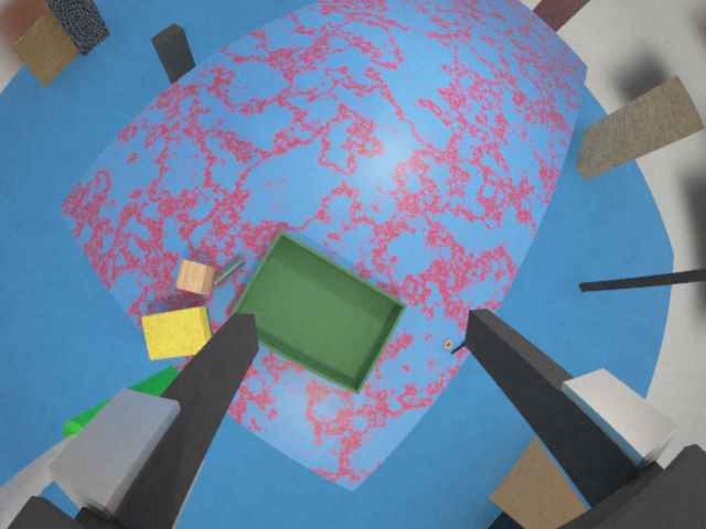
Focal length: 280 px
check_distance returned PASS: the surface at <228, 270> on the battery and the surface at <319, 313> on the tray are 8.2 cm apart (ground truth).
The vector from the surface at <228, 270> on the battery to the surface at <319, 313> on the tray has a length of 8.2 cm.
